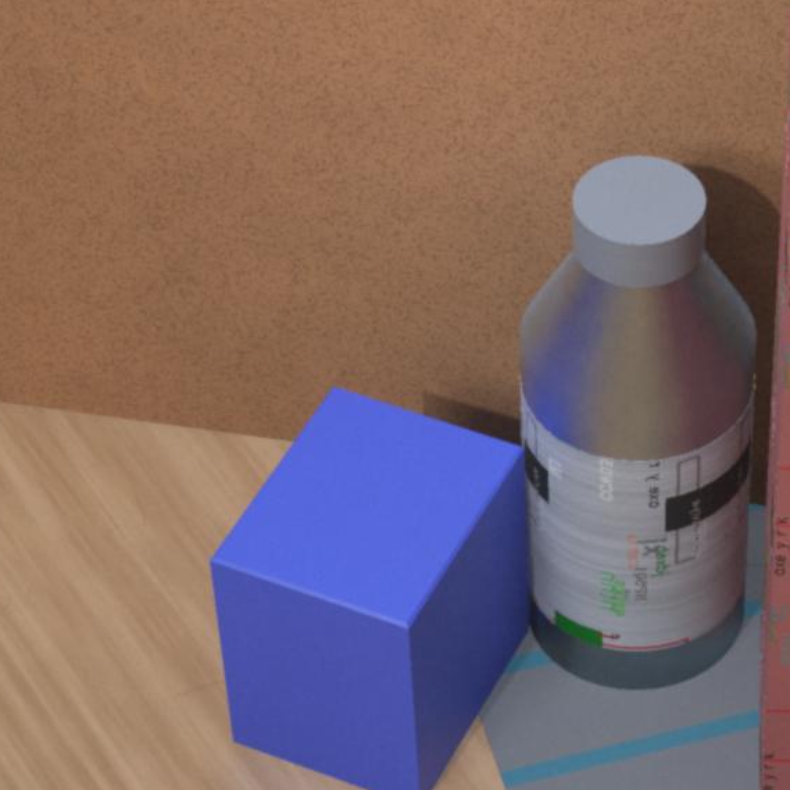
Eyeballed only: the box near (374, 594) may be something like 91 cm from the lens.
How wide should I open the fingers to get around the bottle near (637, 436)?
5.4 cm

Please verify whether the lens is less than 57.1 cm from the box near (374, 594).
no

